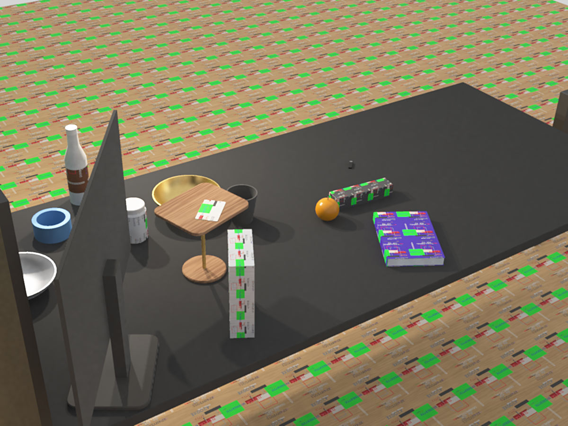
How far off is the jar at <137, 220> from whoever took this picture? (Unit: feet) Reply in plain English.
The depth of the jar at <137, 220> is 6.8ft.
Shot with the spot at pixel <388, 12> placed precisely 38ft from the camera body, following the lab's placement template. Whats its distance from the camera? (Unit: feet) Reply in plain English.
The spot at pixel <388, 12> sits 38ft from the camera.
